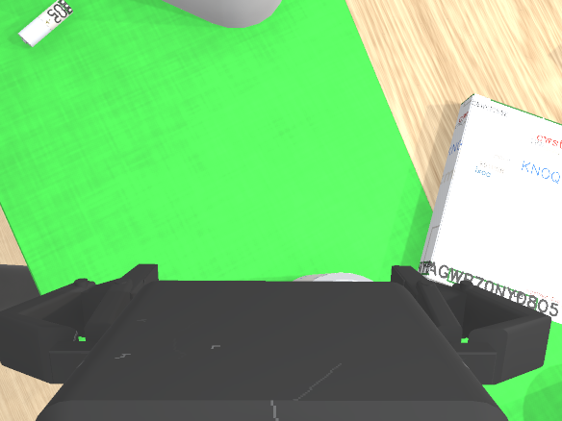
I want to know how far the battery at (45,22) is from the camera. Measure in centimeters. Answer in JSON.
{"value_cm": 34.1}
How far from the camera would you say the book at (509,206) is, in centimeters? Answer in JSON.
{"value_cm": 33.4}
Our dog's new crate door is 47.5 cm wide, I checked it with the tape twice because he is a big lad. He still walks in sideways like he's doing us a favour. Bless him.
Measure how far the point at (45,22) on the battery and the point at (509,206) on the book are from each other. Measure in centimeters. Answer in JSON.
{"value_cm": 44}
